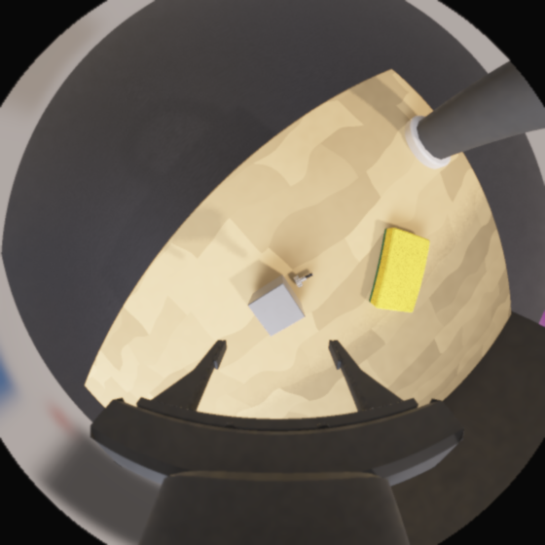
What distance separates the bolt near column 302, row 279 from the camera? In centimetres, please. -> 23.8
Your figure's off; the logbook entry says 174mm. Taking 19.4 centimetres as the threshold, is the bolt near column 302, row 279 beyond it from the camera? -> no
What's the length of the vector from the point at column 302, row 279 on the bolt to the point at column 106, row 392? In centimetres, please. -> 42.2
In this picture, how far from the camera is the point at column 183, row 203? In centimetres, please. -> 77
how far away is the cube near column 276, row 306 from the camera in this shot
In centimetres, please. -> 15.2
